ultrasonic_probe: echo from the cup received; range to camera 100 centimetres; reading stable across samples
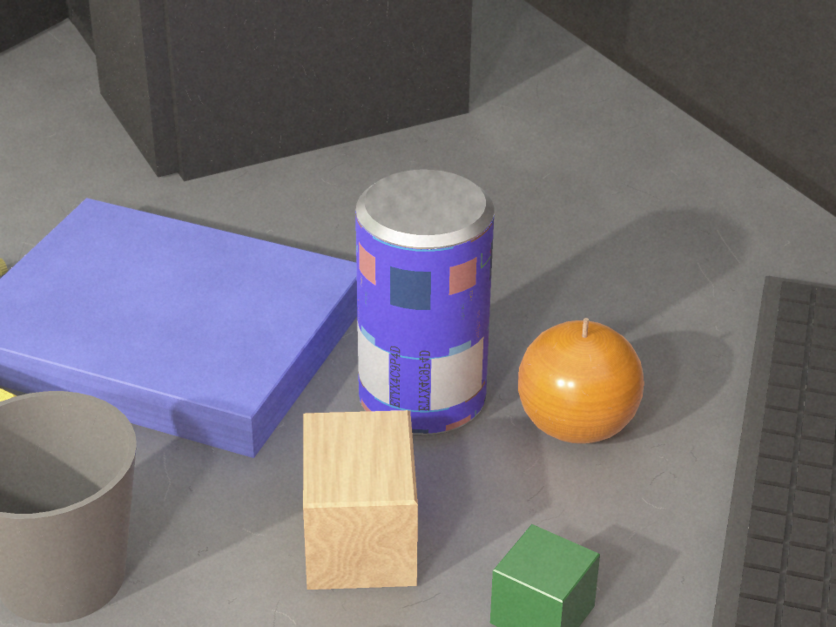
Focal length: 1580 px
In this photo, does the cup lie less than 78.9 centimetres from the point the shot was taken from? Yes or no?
no

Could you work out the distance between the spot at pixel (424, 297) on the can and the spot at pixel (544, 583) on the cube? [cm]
20.7

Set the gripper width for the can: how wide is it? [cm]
8.9

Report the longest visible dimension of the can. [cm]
18.3

